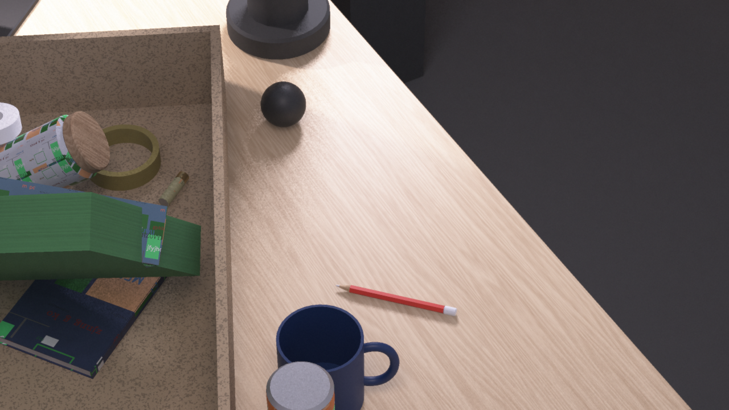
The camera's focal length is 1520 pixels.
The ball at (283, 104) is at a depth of 186 centimeters.
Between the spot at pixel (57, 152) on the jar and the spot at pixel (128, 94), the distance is 22 centimeters.
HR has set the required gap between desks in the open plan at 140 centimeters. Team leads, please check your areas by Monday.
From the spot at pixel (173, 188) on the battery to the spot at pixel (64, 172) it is 15 centimeters.
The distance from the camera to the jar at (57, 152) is 171 centimeters.
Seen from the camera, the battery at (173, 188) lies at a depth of 181 centimeters.
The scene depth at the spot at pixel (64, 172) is 171 centimeters.
